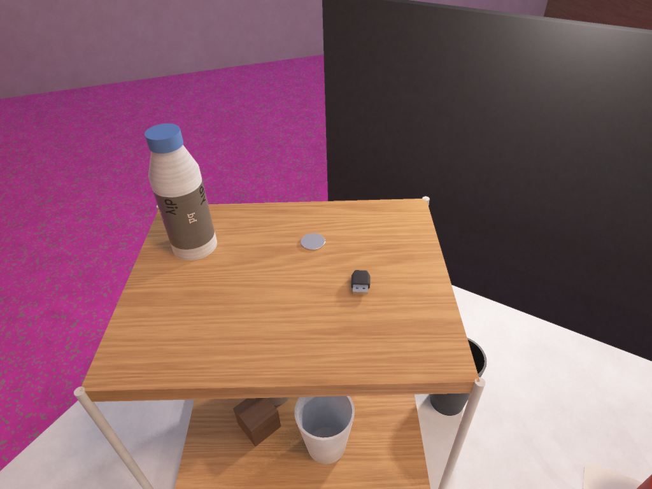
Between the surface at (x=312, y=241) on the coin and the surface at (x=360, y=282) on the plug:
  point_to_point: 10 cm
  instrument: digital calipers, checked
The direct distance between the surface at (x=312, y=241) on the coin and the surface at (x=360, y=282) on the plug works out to 10 cm.
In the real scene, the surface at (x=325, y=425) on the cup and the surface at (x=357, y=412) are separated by 6 cm, point to point.
